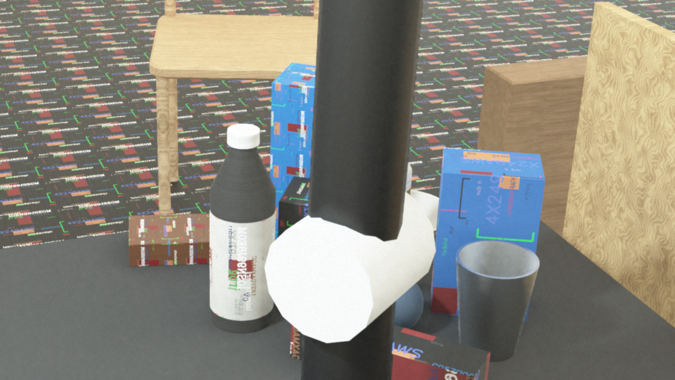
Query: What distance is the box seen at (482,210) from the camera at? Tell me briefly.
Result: Roughly 114.4 centimetres from the viewpoint.
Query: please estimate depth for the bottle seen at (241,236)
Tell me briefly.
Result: 110.2 centimetres from the camera.
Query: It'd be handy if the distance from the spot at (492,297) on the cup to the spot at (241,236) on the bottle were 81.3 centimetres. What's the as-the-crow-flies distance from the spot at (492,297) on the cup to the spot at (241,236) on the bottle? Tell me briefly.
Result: Close to 24.1 centimetres.
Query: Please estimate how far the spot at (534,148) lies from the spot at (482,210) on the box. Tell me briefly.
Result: 131.5 centimetres or so.
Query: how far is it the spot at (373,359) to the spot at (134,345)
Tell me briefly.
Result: approx 31.3 centimetres
